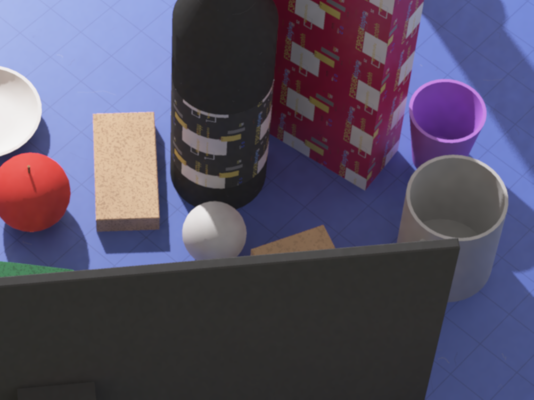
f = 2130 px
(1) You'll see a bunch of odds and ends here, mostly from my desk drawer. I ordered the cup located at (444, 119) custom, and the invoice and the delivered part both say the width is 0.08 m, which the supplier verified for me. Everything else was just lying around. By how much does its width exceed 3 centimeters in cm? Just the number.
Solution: 5
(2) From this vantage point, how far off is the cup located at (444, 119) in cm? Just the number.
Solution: 229
